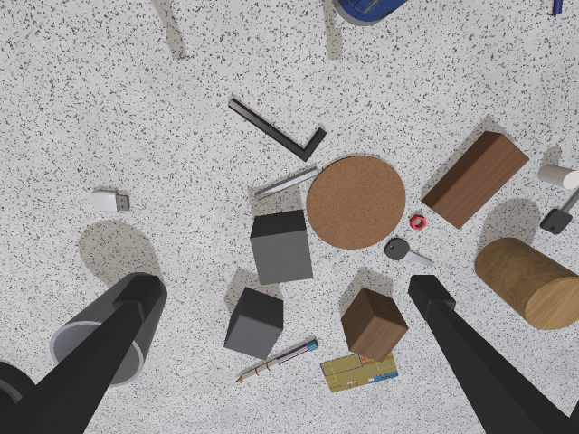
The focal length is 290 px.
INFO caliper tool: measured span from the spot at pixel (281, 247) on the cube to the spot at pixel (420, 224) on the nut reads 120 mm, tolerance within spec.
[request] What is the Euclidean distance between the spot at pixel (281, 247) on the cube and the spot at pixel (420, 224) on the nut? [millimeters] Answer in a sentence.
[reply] Taking depth into account, the spot at pixel (281, 247) on the cube and the spot at pixel (420, 224) on the nut are 120 mm apart.
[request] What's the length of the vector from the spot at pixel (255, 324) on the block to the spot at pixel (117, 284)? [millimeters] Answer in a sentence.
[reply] Measured point to point, the spot at pixel (255, 324) on the block and the spot at pixel (117, 284) are 117 mm apart.
